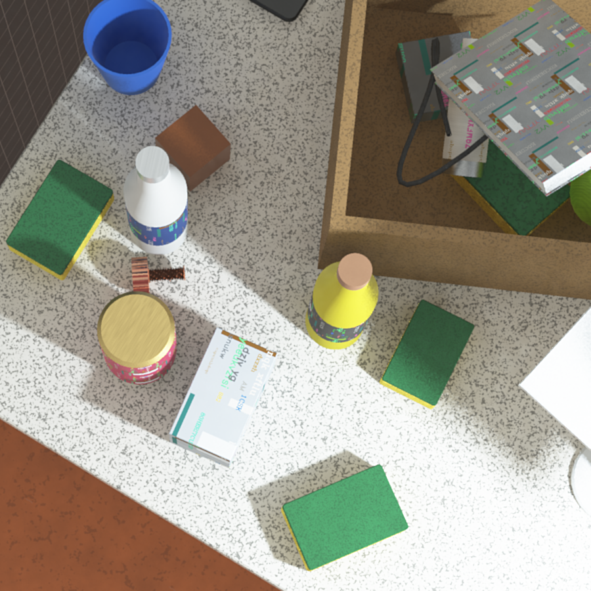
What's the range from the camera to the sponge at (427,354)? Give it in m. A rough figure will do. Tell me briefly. 1.7 m.
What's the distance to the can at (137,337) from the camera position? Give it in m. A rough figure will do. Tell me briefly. Approximately 1.6 m.
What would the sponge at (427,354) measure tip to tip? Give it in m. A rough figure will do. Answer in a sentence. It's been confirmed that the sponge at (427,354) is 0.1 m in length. It's 0.1 m long.
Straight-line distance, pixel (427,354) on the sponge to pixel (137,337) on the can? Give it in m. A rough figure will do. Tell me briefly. 0.3 m
